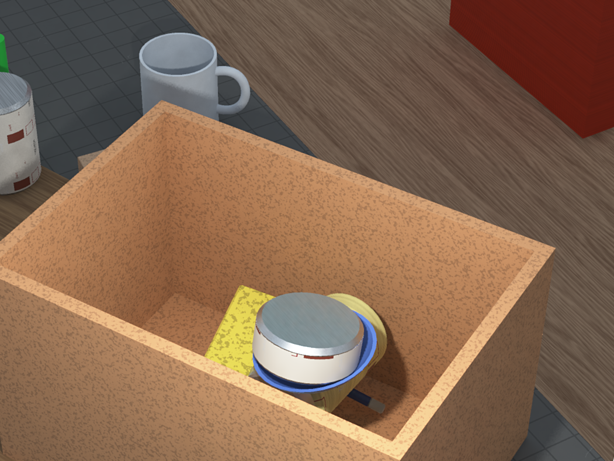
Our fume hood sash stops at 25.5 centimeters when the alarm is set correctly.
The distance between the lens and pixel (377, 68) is 303.2 centimeters.
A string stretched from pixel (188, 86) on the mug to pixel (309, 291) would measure 34.8 centimeters.
